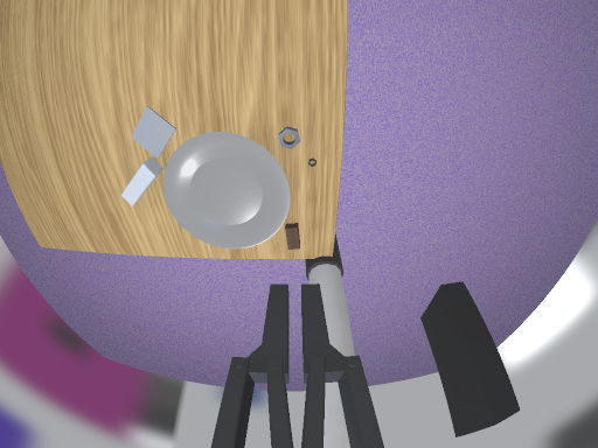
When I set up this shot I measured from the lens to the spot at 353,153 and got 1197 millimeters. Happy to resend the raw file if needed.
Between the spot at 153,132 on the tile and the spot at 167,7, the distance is 233 millimeters.
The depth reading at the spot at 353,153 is 1197 millimeters.
